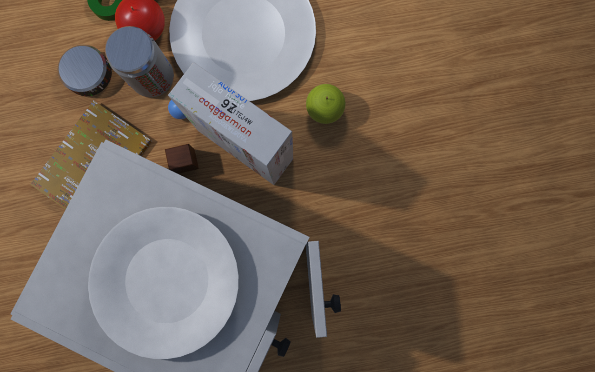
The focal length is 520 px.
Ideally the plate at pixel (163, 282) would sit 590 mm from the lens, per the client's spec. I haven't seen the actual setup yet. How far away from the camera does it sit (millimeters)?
~674 mm
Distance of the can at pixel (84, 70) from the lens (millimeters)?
~898 mm
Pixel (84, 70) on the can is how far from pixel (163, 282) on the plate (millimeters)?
~440 mm
